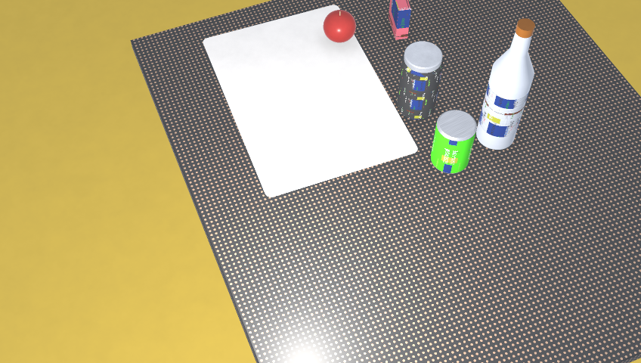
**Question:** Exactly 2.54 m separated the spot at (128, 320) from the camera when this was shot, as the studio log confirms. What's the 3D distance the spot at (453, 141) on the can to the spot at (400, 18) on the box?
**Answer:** 0.44 m

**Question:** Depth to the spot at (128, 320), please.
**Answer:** 2.54 m

